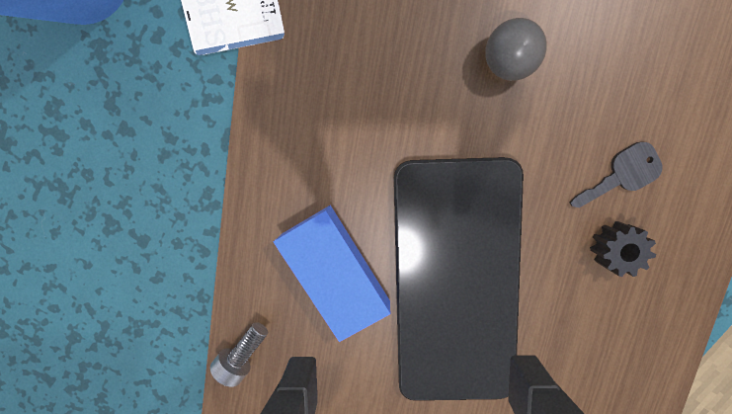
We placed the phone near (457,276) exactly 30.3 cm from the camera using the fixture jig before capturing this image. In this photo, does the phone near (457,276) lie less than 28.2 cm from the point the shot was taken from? no
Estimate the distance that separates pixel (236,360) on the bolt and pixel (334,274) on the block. about 10.4 cm
